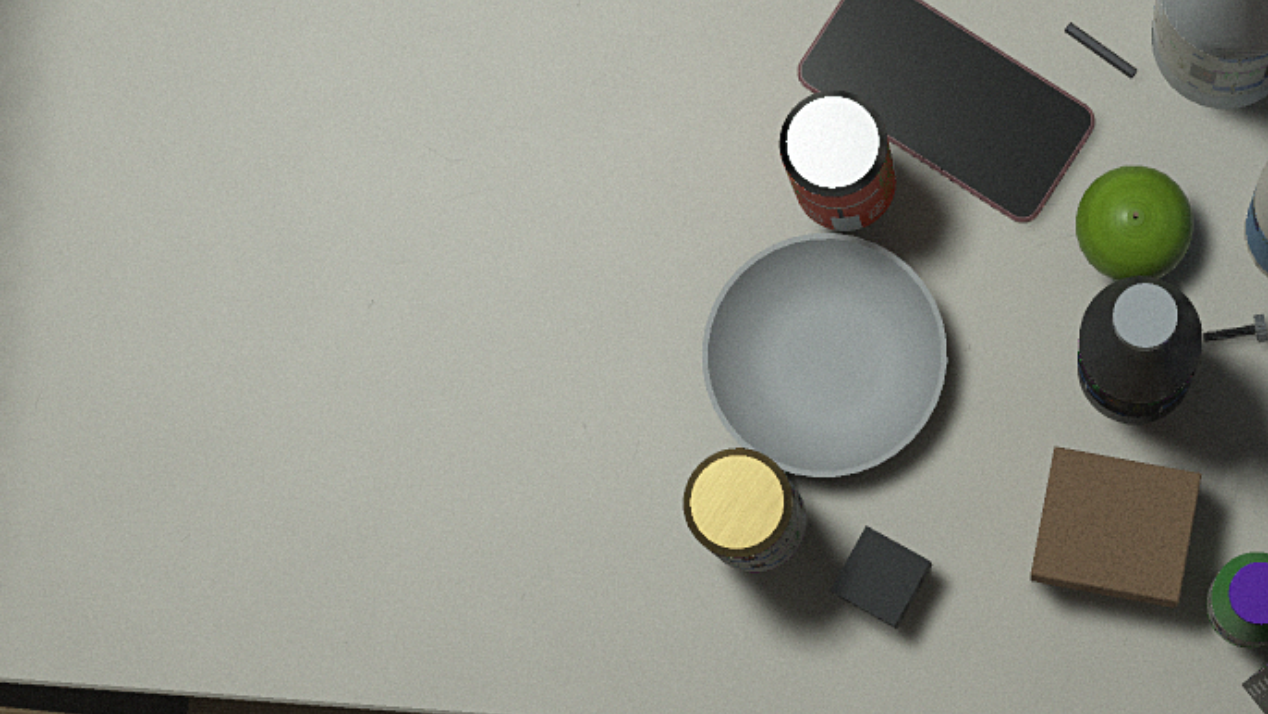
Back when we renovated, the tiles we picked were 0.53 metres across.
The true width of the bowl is 0.12 metres.
